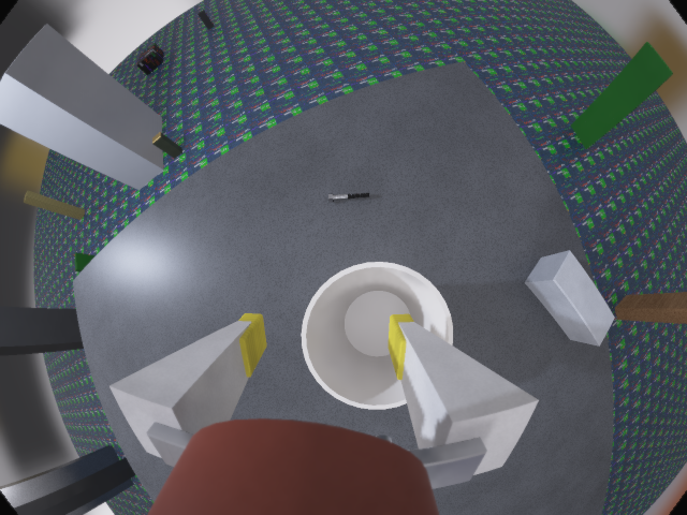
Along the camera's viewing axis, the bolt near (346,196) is 230 mm out.
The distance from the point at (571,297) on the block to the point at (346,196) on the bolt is 217 mm.
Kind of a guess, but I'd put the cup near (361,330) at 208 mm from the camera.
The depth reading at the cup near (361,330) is 214 mm.
